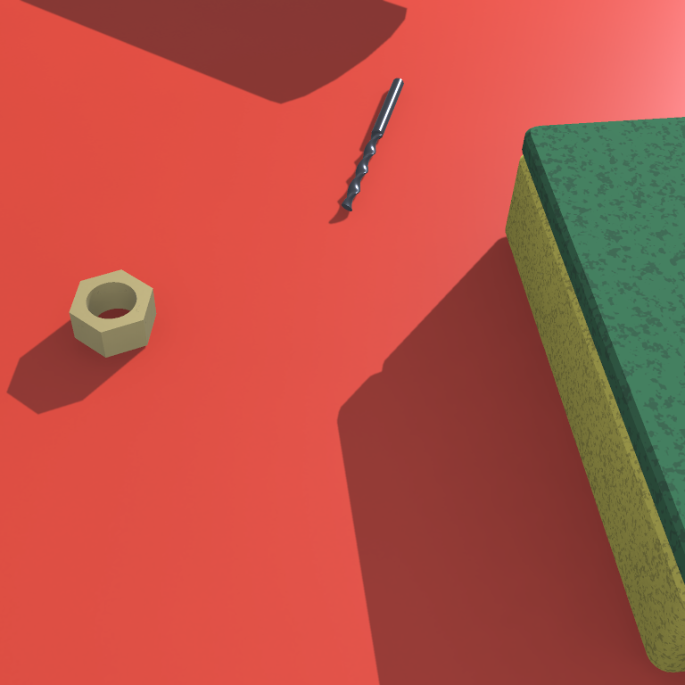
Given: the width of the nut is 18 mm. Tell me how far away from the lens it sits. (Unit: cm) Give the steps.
Actual size = 1.8 cm (given)
Edge pixels: (72, 325), (154, 302)
Size in pixels = sqrt((154 - 72)^2 + (325 - 302)^2) = 85 px
Focal length: about 1080 px
Distance from the camera = focal length * actual size / size in pixels = 1080 * 1.8 / 85 = 22.9 cm
